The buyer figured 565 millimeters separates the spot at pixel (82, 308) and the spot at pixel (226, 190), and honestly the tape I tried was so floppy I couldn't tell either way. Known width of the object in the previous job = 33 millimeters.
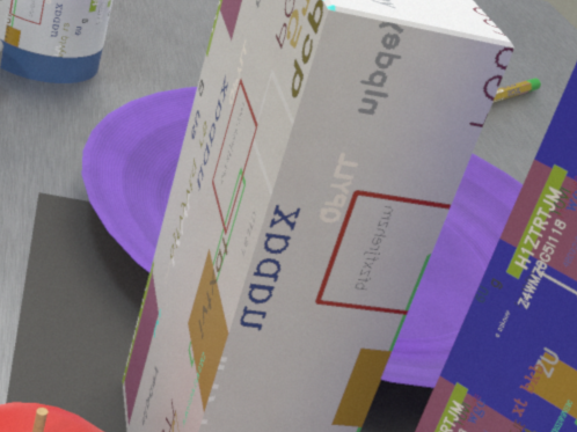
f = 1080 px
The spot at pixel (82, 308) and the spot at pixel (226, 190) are 151 millimeters apart.
